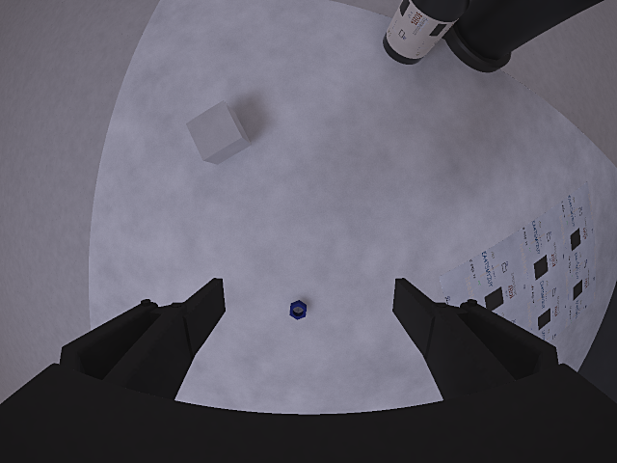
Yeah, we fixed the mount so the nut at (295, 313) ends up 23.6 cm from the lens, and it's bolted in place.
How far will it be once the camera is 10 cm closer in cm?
13.6 cm
